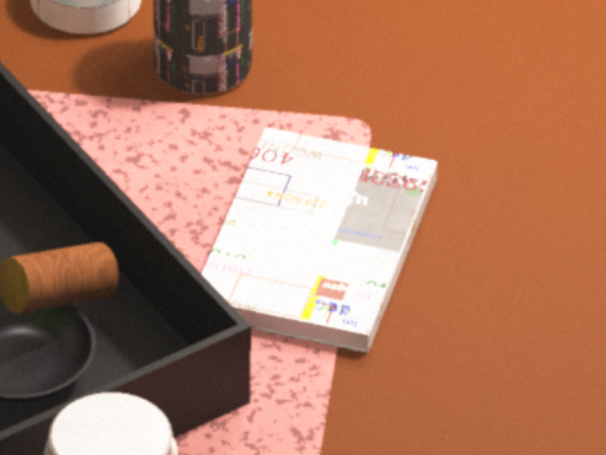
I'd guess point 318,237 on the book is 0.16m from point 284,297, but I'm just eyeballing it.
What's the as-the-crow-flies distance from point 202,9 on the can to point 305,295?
They're about 0.26m apart.
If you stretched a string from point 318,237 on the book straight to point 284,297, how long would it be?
roughly 0.07m
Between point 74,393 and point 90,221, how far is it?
Straight line: 0.16m.
